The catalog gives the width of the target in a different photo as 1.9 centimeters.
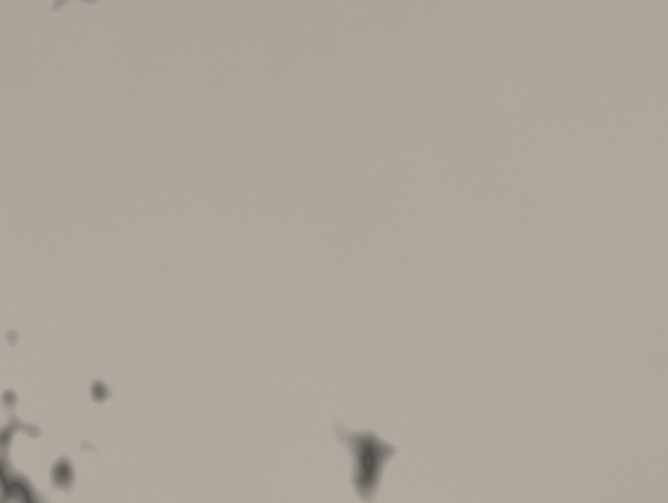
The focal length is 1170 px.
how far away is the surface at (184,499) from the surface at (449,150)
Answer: 5.7 centimeters
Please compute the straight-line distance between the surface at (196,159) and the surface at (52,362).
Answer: 3.4 centimeters
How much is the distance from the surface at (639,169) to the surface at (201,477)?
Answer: 6.9 centimeters
